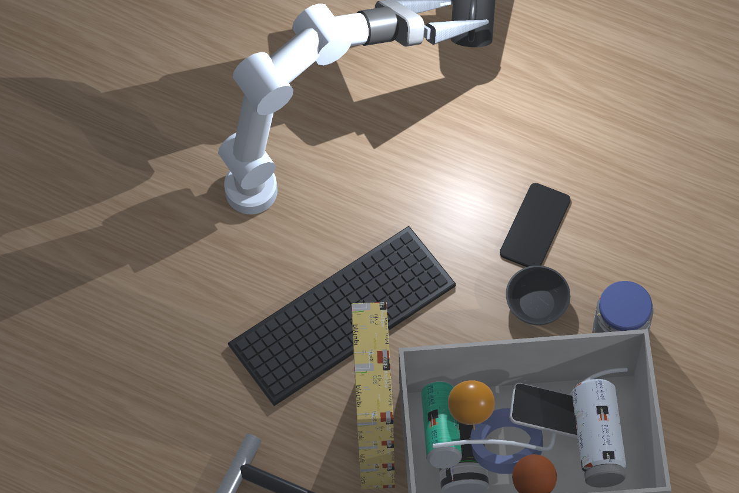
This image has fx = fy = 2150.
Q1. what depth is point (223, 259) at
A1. Point (223, 259) sits 3.52 m from the camera.

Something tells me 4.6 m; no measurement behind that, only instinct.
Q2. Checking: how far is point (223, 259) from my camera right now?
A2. Point (223, 259) is at a depth of 3.52 m.

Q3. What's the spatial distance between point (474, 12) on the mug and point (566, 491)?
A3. Straight-line distance, point (474, 12) on the mug to point (566, 491): 0.78 m.

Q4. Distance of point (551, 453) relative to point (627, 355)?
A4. A string stretched from point (627, 355) to point (551, 453) would measure 0.19 m.

